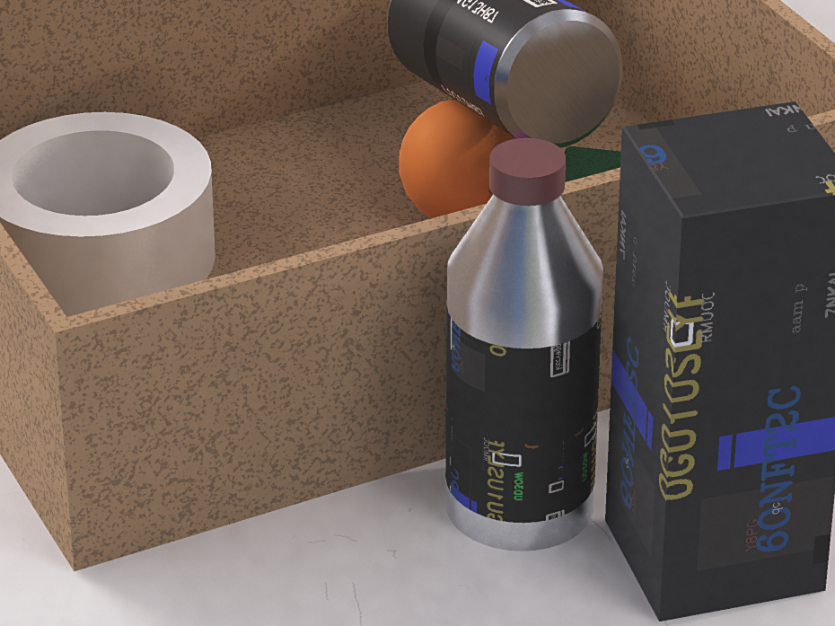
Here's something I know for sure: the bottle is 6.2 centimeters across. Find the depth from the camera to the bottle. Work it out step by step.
Real size = 6.2 cm (as stated)
Edges: (446, 343), (600, 346)
Size in the image = sqrt((600 - 446)^2 + (346 - 343)^2) = 154 px
Focal length ≈ 2990 px
Distance = focal length * real size / size in the image = 2990 * 6.2 / 154 = 120.4 cm
